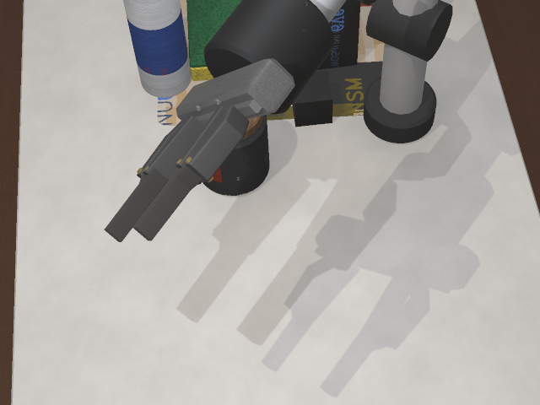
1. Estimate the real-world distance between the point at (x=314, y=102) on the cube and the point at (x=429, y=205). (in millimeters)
approx. 170 millimeters
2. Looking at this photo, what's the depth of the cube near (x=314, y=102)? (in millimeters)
approx. 1138 millimeters
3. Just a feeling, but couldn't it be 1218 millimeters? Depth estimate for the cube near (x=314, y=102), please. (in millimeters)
approx. 1138 millimeters
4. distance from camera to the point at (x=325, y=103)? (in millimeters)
approx. 1141 millimeters
